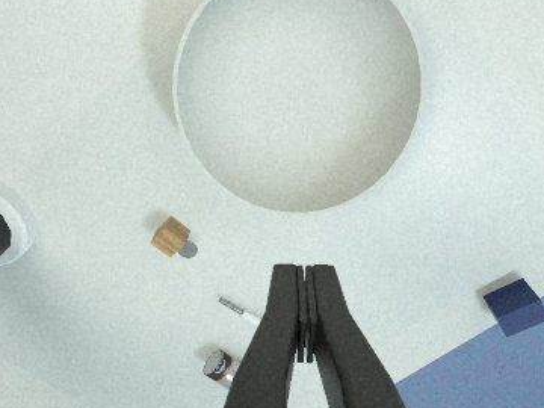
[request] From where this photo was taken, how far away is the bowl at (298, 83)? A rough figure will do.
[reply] 34 cm.
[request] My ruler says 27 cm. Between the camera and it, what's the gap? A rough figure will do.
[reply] 27 cm.
